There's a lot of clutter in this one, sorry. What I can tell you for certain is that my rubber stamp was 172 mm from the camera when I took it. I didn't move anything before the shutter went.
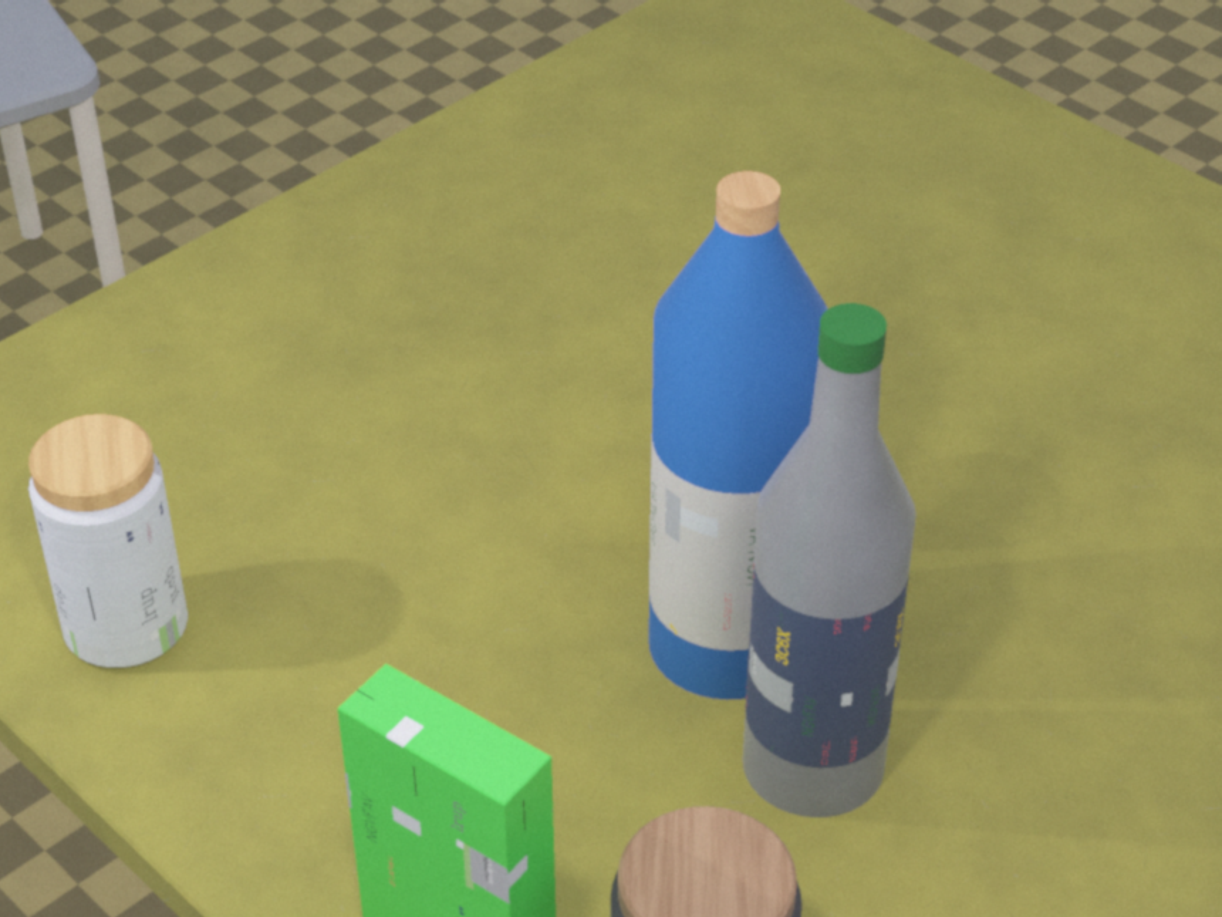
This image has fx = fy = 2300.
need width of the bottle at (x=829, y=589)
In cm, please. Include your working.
Distance from the camera: about 111.1 cm
Edge pixels: (755, 553), (908, 566)
Apparent size = sqrt((908 - 755)^2 + (566 - 553)^2) = 154 px
Real size = distance from the camera * apparent size / focal length = 111.1 * 154 / 2300 = 7.4 cm
